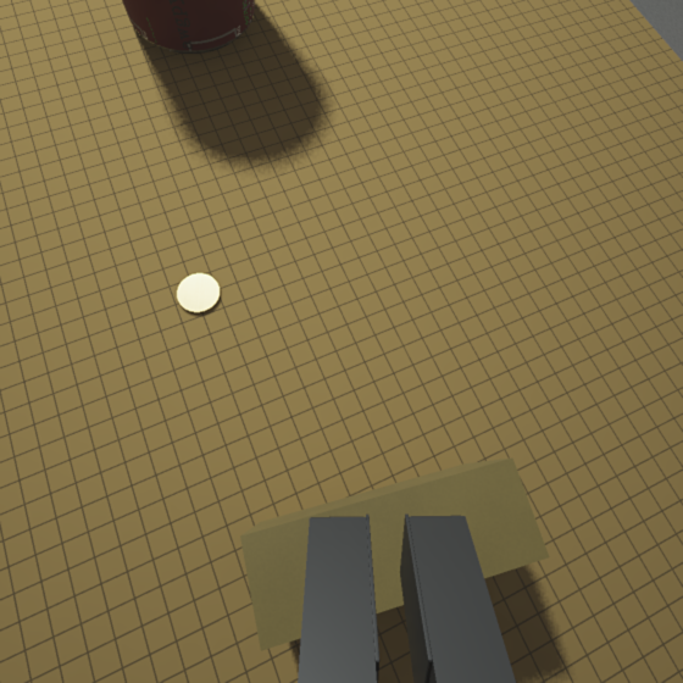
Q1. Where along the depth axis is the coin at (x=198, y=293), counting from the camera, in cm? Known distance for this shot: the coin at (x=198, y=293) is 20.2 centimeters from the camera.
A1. 20.2

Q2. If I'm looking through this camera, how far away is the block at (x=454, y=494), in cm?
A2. 13.6

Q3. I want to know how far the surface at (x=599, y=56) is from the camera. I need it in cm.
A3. 26.8

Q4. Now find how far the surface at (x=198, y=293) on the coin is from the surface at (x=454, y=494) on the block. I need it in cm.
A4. 14.1

